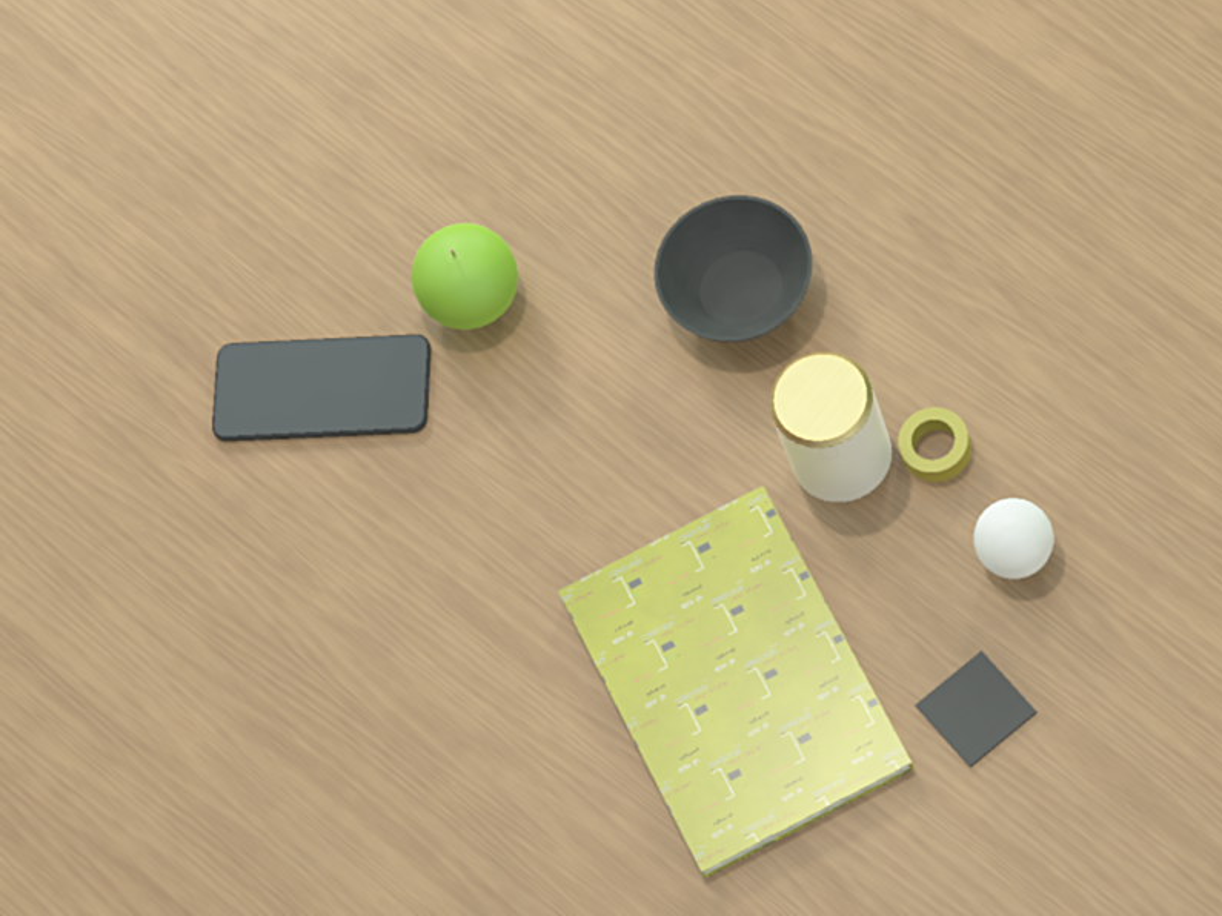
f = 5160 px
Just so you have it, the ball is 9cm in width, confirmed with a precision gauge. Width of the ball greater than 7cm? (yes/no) yes
